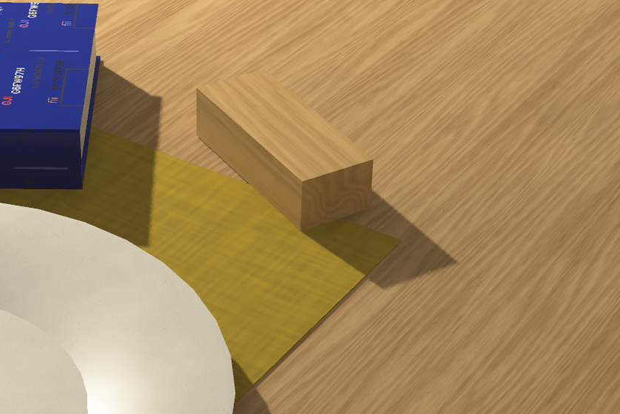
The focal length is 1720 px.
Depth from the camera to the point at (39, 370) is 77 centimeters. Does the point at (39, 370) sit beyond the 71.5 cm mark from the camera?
Yes
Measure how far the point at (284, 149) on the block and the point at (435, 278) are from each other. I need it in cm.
10.6 cm
